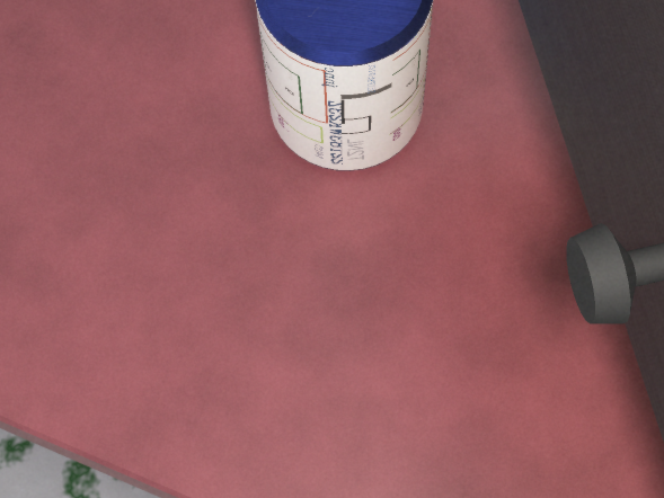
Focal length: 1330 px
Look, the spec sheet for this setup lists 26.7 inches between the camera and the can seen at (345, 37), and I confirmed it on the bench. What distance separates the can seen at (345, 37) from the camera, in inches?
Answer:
Along the camera's viewing axis, the can seen at (345, 37) is 26.7 inches out.
